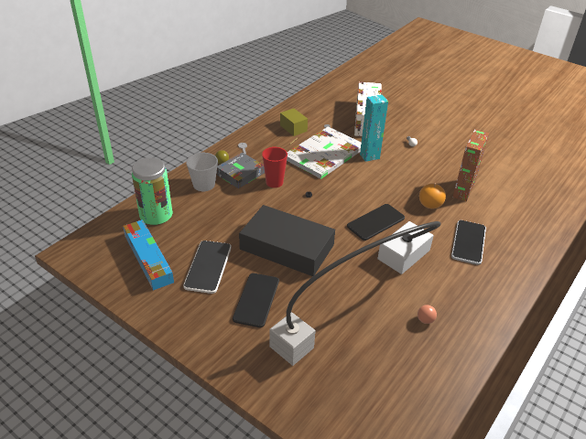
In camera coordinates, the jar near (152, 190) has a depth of 1.4 m.
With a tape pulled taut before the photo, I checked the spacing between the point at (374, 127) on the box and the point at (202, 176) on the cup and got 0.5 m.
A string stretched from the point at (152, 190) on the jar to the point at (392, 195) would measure 0.6 m.
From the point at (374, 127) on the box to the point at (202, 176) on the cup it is 0.5 m.
